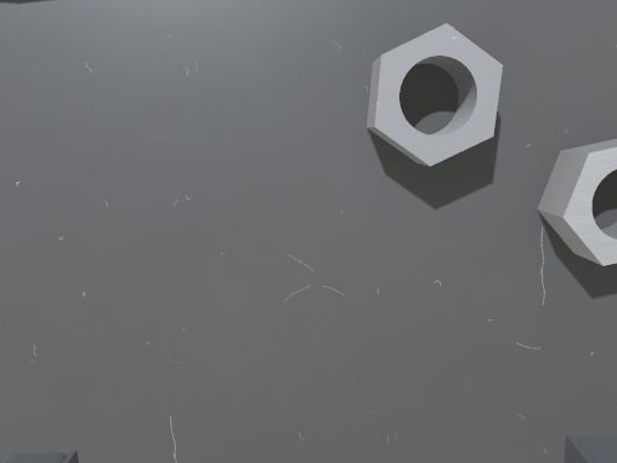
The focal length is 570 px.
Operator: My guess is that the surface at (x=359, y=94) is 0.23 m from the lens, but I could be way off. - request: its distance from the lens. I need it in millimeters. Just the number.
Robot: 199
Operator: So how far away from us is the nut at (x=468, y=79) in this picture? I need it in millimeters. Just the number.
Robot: 185
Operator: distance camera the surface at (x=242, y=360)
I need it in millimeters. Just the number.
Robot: 215
